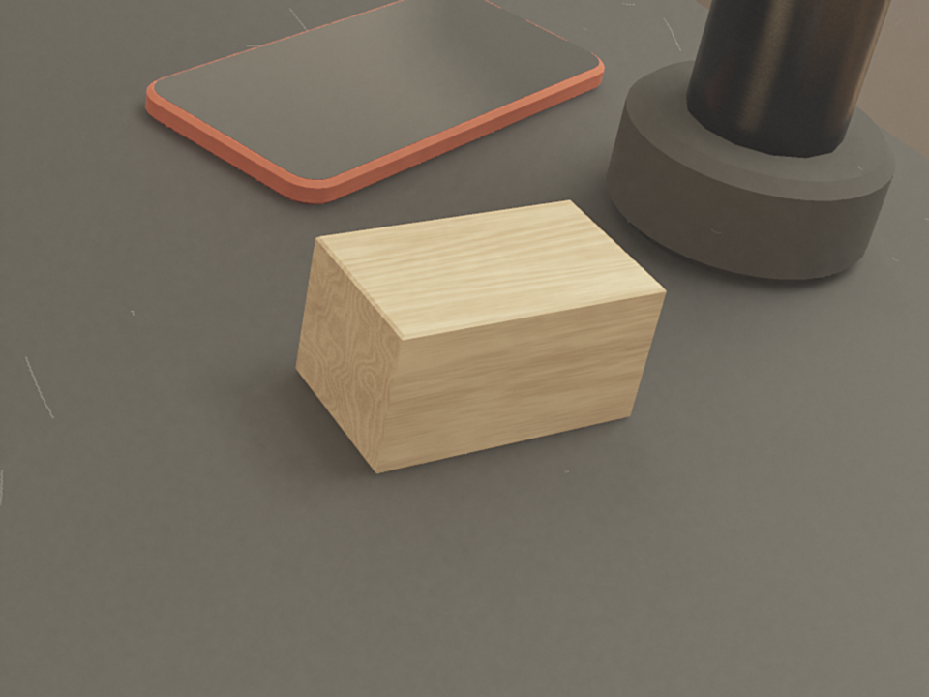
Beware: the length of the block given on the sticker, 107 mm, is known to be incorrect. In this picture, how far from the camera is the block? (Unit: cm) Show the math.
Physical size: about 9.1 cm
Edges: (296, 362), (660, 309)
Apparent size = sqrt((660 - 296)^2 + (362 - 309)^2) = 368 px
Focal length: about 1760 px
Depth = focal length * physical size / apparent size = 1760 * 9.1 / 368 = 43.5 cm
